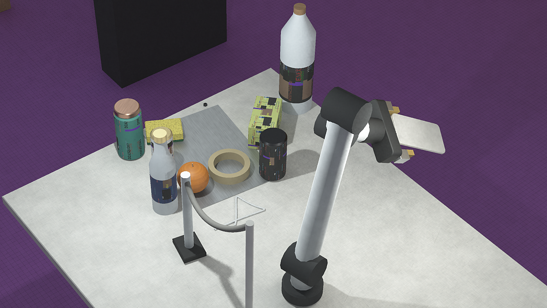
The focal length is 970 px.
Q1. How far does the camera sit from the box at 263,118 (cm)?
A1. 242

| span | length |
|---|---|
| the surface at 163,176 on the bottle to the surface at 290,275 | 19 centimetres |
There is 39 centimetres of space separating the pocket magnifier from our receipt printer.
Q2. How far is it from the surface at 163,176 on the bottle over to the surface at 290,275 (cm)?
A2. 19

